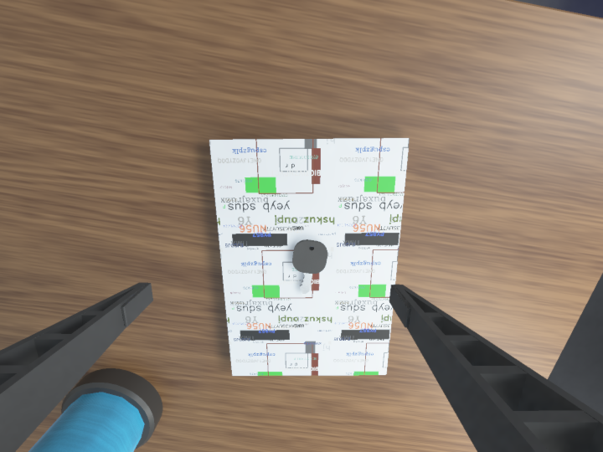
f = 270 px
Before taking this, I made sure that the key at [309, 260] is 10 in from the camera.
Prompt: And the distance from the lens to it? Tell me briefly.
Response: The distance from the camera to the key at [309, 260] is 10 in.

